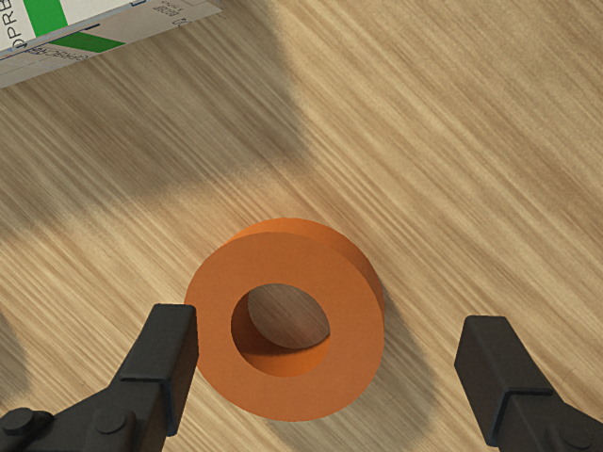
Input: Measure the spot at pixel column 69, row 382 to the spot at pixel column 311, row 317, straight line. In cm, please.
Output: 10.6 centimeters.
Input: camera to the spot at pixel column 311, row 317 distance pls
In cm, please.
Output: 16.5 centimeters.
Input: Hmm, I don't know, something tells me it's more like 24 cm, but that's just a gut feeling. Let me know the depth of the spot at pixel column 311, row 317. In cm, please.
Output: 16.5 centimeters.
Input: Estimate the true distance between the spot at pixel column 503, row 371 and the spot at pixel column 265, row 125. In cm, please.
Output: 9.9 centimeters.
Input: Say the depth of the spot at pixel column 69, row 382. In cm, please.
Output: 19.1 centimeters.
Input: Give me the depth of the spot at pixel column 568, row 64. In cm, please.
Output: 13.2 centimeters.
